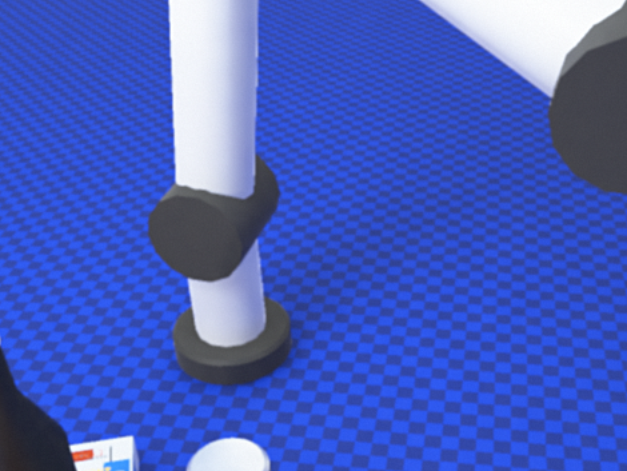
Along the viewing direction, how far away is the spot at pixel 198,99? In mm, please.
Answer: About 829 millimetres.
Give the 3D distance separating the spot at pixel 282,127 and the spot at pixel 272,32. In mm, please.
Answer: About 424 millimetres.
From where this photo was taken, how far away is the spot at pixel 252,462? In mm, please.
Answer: About 725 millimetres.
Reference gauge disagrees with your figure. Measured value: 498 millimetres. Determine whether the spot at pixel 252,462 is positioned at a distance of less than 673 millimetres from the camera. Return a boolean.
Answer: True
